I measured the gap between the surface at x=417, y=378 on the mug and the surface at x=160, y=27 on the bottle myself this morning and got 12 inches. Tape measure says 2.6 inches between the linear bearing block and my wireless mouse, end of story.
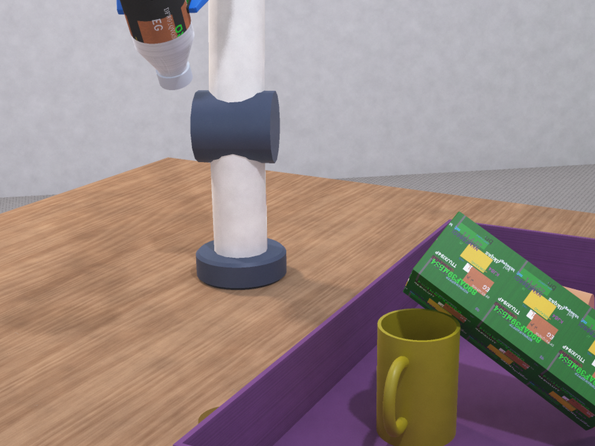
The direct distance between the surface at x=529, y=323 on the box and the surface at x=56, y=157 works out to 123.3 inches.
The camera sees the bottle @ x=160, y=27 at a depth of 25.2 inches.
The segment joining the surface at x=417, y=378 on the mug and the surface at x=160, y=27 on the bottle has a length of 12 inches.
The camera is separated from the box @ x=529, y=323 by 25.6 inches.
